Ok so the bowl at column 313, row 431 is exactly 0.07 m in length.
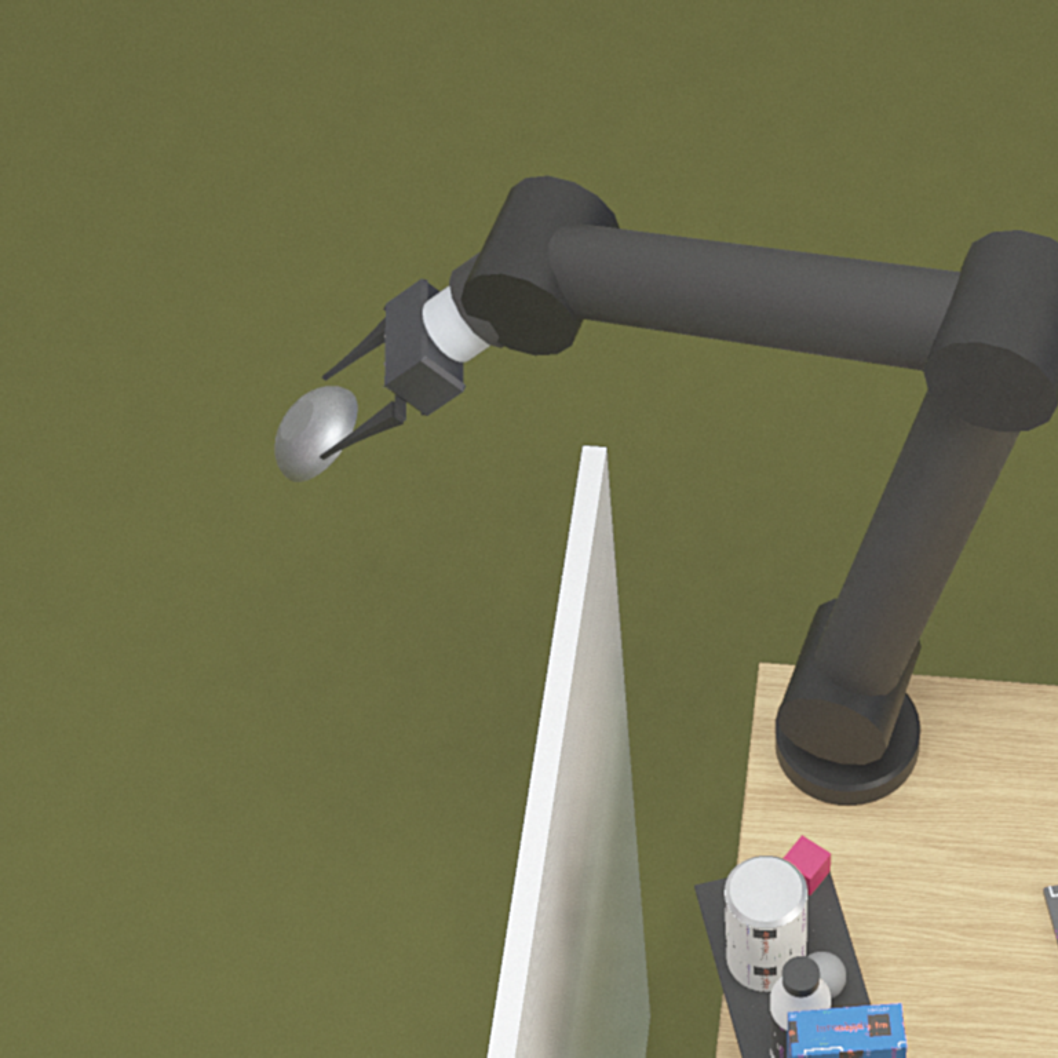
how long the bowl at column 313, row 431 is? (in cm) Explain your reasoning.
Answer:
Actual span: about 7.0 cm (from the question)
Answer: 7.0 cm
